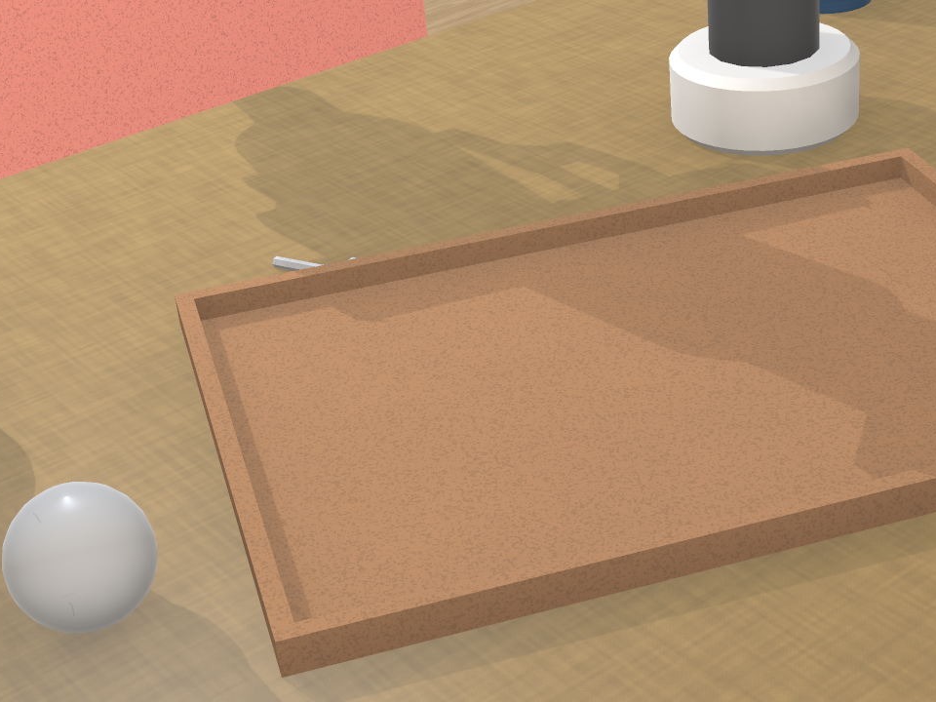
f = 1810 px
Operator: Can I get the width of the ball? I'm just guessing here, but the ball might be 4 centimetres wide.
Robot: 4.2 centimetres
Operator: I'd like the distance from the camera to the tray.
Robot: 60.5 centimetres
